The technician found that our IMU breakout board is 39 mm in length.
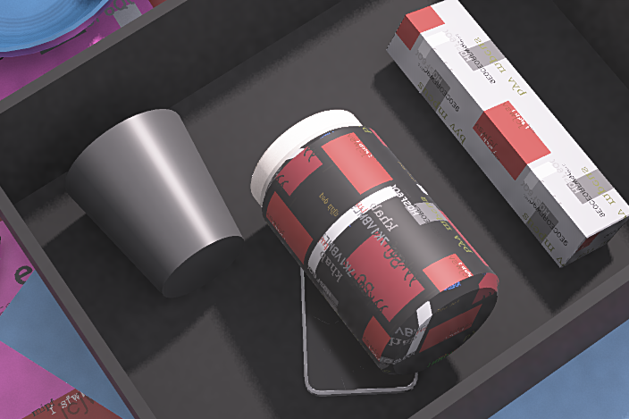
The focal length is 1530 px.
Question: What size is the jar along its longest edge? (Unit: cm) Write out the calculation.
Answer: Distance from the camera ≈ 91.9 cm
Edges: (286, 132), (458, 347)
Span in the image = √((458 - 286)² + (347 - 132)²) = 275 px
Actual span = distance from the camera · span in the image / focal length = 91.9 · 275 / 1530 = 16.5 cm
